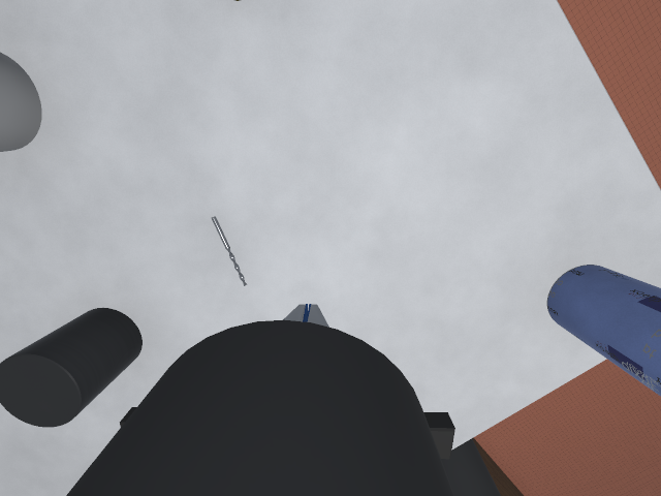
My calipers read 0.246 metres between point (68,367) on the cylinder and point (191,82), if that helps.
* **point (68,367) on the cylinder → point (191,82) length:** 0.246 metres.
